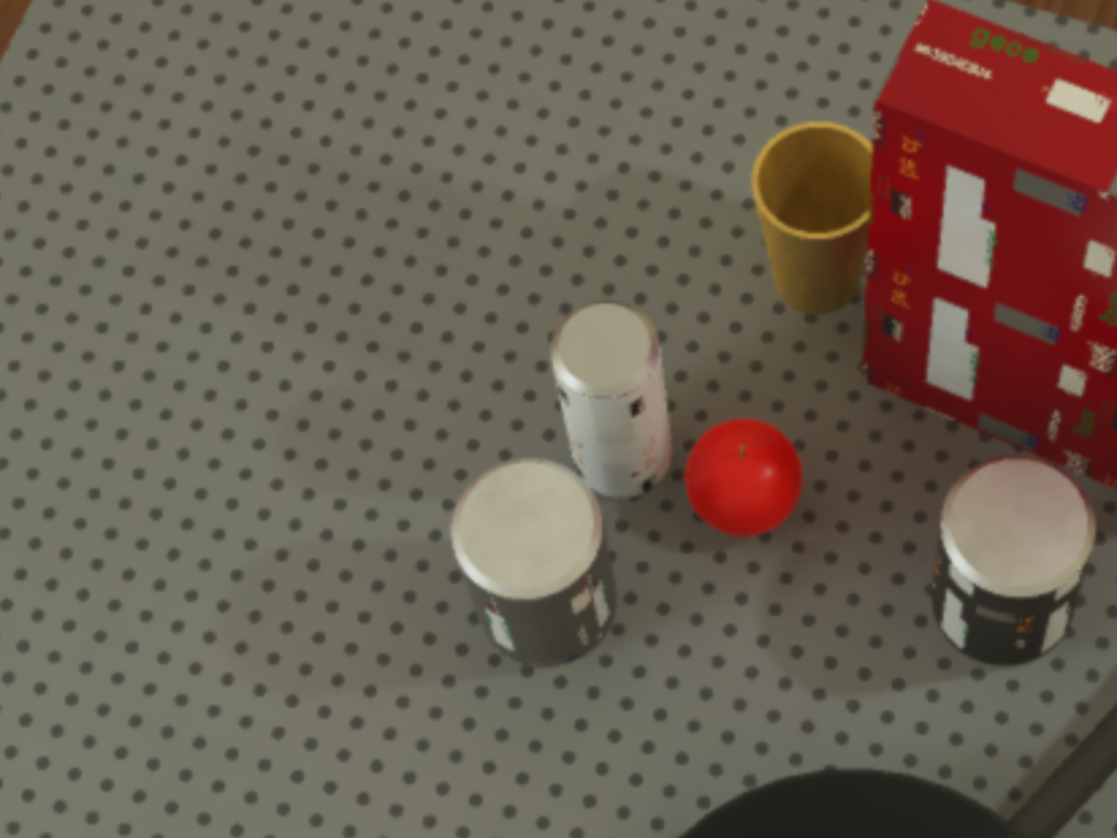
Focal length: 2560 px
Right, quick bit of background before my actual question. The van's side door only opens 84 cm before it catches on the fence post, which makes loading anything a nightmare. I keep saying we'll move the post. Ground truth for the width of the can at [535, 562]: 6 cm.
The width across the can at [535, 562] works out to 6 cm.
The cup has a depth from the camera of 116 cm.
